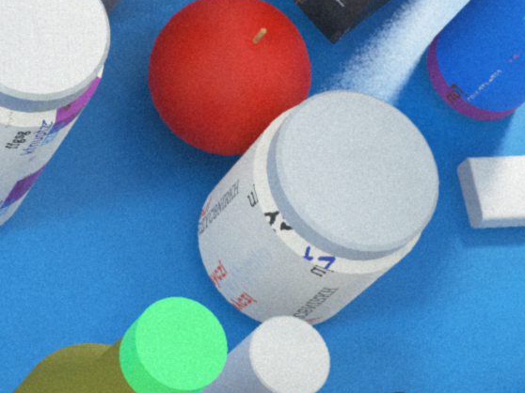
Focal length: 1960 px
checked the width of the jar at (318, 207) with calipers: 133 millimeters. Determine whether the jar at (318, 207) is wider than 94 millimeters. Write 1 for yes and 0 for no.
1
